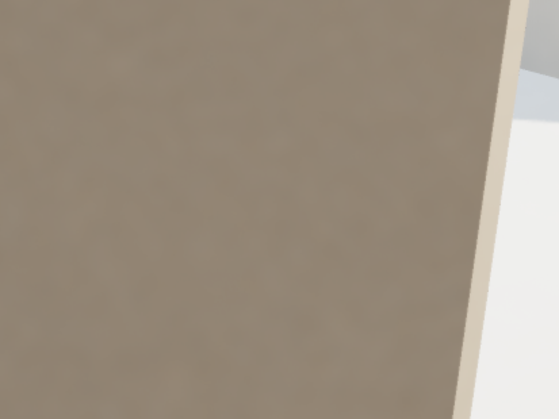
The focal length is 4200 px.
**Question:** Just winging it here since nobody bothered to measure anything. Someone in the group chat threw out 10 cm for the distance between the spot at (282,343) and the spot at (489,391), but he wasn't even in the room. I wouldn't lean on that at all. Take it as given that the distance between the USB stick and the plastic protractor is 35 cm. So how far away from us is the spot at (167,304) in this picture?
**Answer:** about 108.5 cm

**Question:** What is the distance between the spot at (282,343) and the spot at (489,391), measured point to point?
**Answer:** about 16.7 cm

